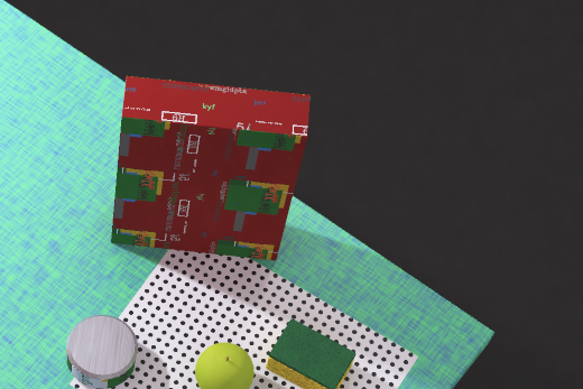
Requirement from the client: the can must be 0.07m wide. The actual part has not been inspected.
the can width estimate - 0.08m.
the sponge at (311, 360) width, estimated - 0.09m.
